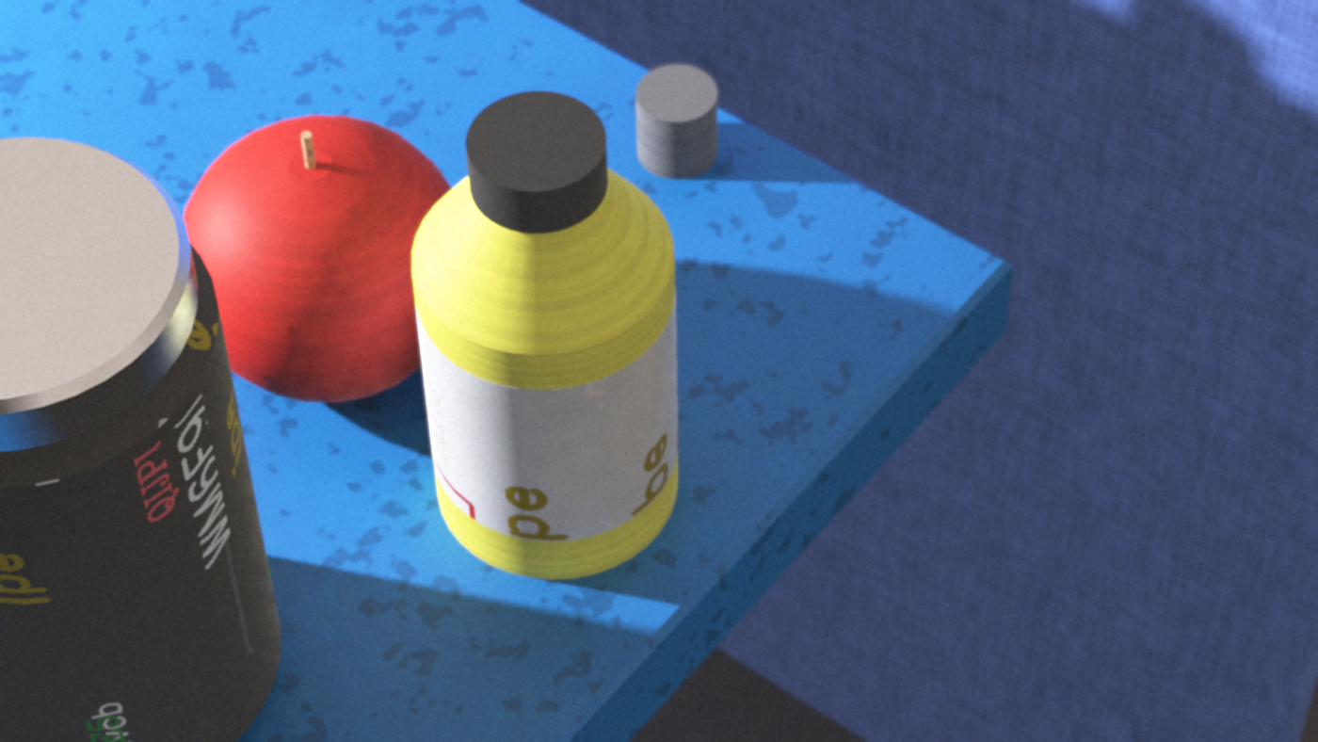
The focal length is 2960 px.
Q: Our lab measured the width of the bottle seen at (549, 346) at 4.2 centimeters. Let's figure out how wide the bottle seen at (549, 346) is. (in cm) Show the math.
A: True size ≈ 4.2 cm, as given
So the width is 4.2 cm.
